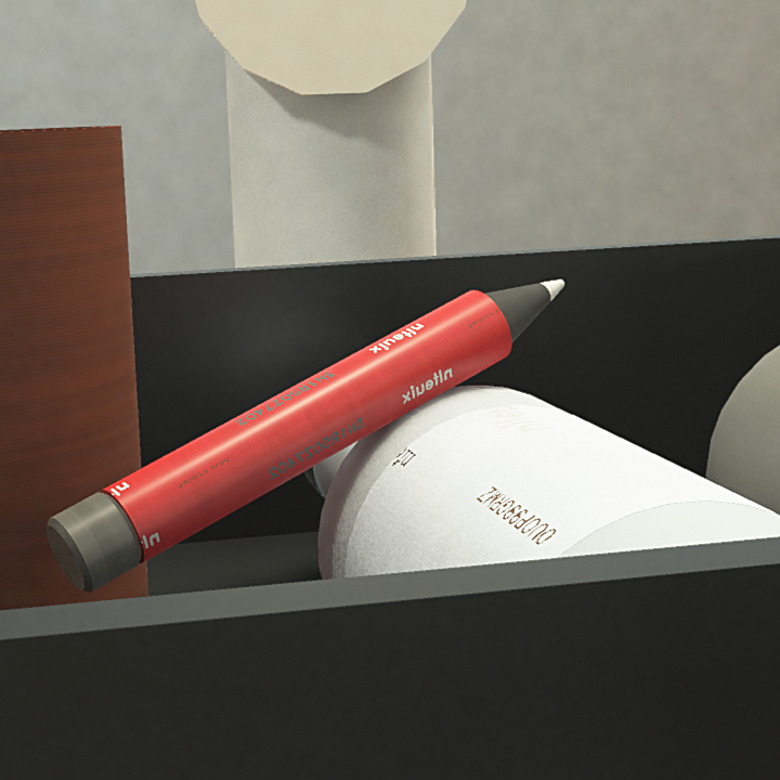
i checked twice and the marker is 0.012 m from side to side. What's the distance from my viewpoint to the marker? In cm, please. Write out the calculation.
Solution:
Actual size = 1.2 cm (given)
Edge pixels: (292, 388), (329, 456)
Size in pixels = sqrt((329 - 292)**2 + (456 - 388)**2) = 77 px
Focal length ~ 1630 px
Depth = focal length * actual size / size in pixels = 1630 * 1.2 / 77 = 25.4 cm
